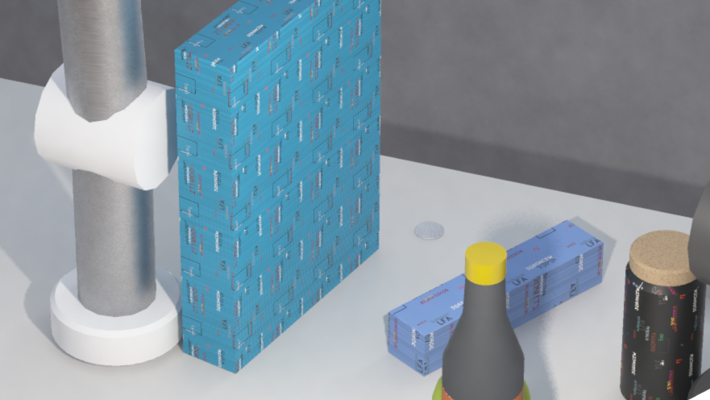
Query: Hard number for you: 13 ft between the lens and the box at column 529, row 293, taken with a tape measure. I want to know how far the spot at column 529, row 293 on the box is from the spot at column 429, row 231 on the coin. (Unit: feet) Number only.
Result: 0.6
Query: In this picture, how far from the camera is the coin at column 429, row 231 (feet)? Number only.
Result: 13.5
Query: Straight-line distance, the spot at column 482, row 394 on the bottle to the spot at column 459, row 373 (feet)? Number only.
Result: 0.1
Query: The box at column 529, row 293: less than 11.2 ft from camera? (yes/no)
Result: no
